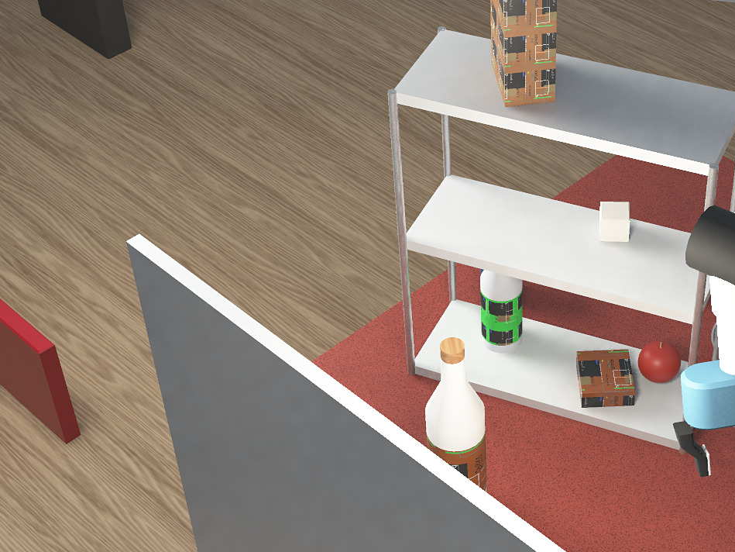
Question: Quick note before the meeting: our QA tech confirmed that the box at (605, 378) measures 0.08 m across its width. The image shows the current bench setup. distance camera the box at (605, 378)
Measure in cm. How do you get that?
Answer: True span ≈ 8.0 cm (from the question)
Edges: (577, 379), (632, 377)
Span in the image = sqrt((632 - 577)^2 + (379 - 377)^2) = 55 px
Focal length ≈ 1500 px
Depth = focal length * true span / span in the image = 1500 * 8.0 / 55 = 218.2 cm
